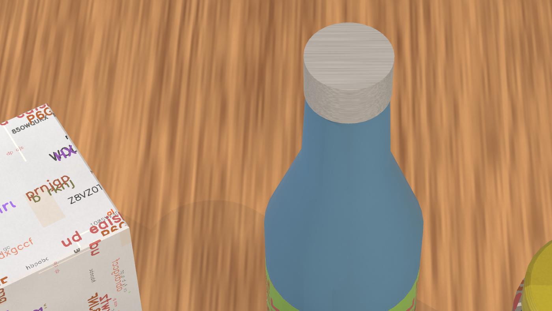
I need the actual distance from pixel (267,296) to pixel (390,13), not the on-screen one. 270 mm
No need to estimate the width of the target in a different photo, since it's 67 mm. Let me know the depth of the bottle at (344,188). 542 mm
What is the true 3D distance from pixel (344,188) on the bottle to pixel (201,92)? 276 mm
